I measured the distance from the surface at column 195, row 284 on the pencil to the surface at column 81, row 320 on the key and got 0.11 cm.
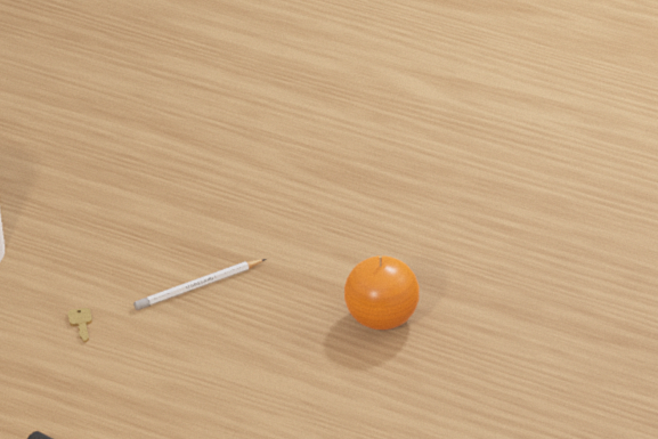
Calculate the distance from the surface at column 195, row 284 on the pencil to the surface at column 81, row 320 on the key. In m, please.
It looks closer to 0.11 m, so I'd double-check that 0.11 cm.

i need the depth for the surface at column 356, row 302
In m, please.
About 2.69 m.

